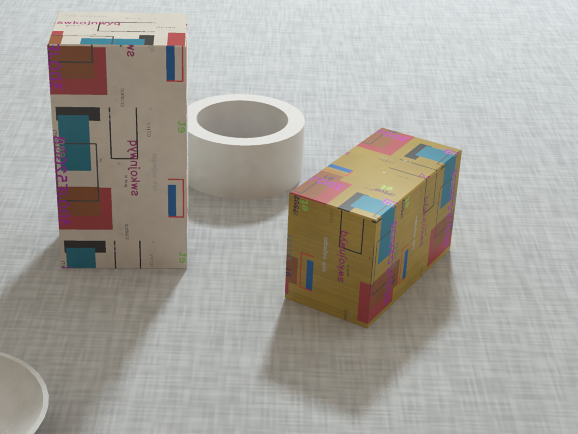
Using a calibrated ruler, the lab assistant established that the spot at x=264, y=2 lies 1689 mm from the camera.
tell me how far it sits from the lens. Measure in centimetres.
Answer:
168.9 cm.
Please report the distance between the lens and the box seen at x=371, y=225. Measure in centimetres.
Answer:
92.4 cm.
